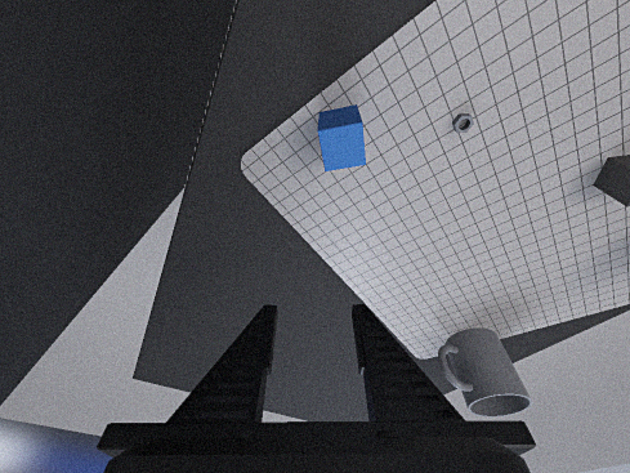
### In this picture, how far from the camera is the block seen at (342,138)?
Measured from the camera, the block seen at (342,138) is 18.7 cm away.

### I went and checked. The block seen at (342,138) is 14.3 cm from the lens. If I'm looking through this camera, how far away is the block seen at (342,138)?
The camera is separated from the block seen at (342,138) by 14.3 cm.

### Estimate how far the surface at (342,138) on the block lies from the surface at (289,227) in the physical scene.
Measured point to point, the surface at (342,138) on the block and the surface at (289,227) are 10.1 cm apart.

